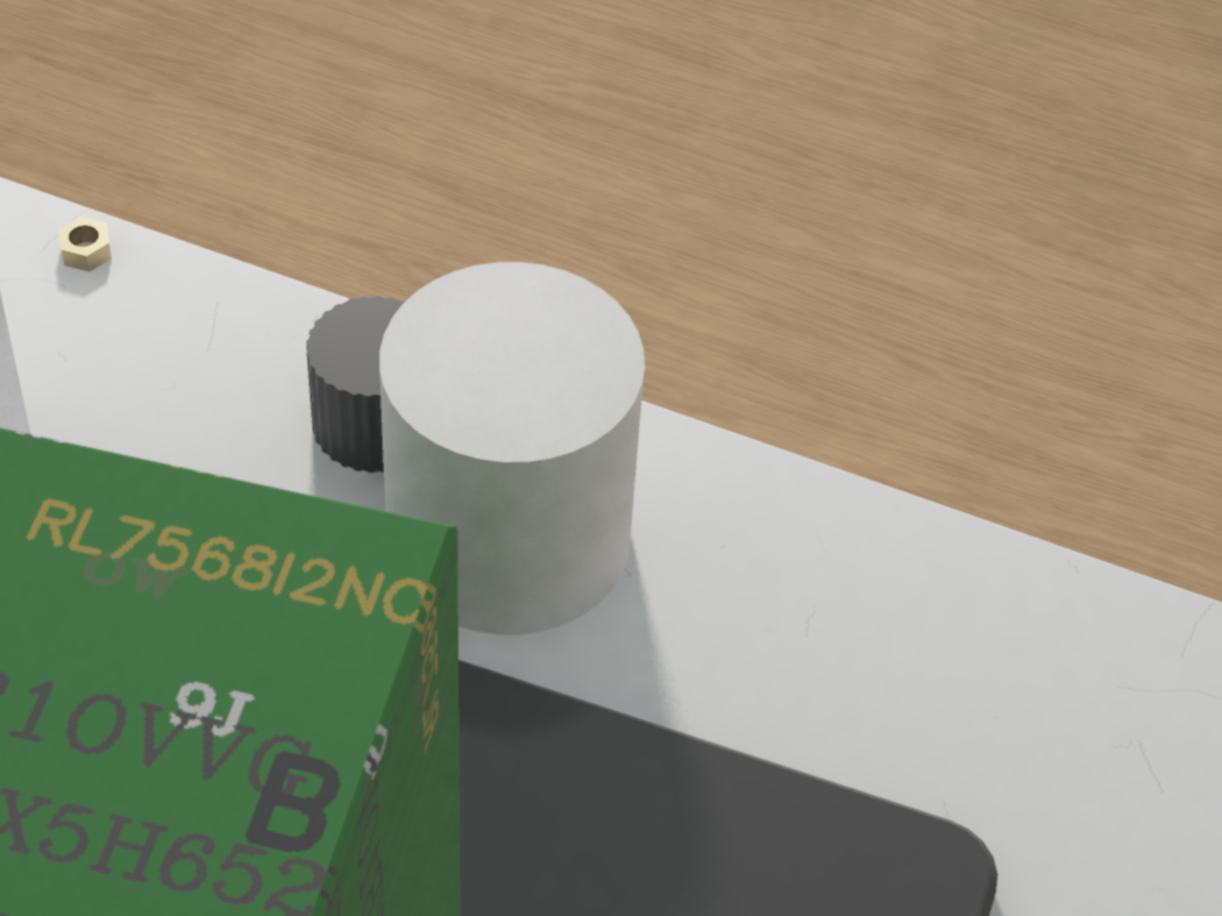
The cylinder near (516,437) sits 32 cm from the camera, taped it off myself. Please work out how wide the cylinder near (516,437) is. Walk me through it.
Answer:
Distance from the camera = 32.0 cm (from the question)
Edges: (383, 448), (637, 448)
Span in pixels = 637 - 383 = 254 px
Focal length: about 2510 px
True span = distance from the camera * span in pixels / focal length = 32.0 * 254 / 2510 = 3.2 cm
